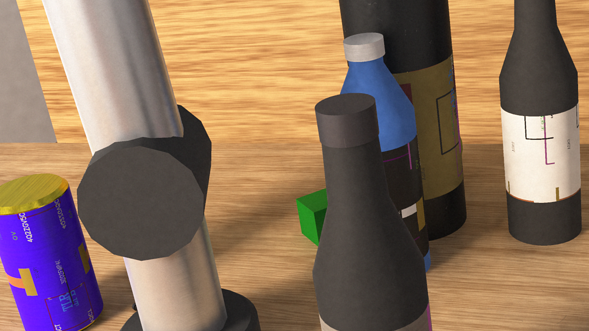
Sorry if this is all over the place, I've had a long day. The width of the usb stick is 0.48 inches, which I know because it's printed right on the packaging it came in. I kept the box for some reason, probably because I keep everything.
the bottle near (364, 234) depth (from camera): 17.1 inches.
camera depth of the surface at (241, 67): 48.1 inches.
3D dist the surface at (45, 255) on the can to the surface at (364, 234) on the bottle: 12.9 inches.
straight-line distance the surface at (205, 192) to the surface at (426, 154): 9.1 inches.
